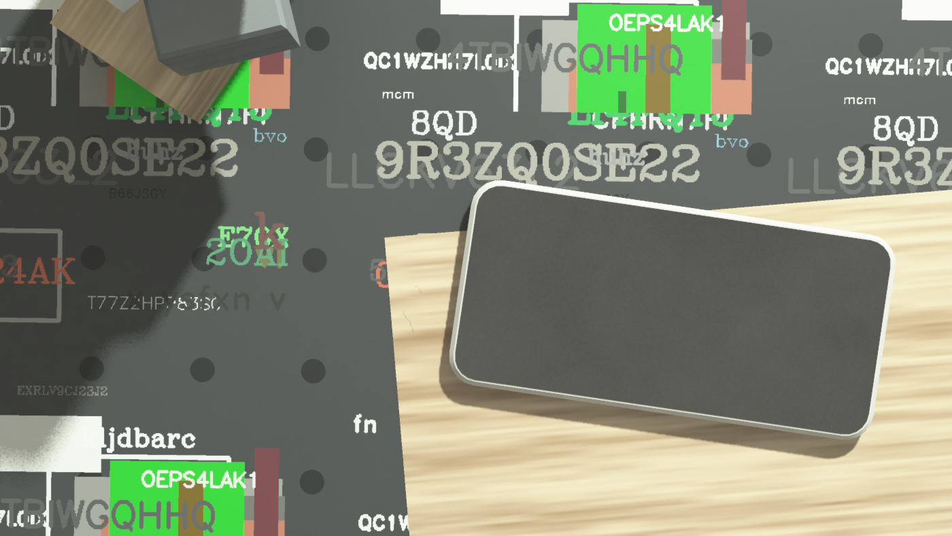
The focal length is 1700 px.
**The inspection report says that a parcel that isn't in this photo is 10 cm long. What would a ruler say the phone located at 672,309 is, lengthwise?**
14.7 cm.

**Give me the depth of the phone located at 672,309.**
58.3 cm.

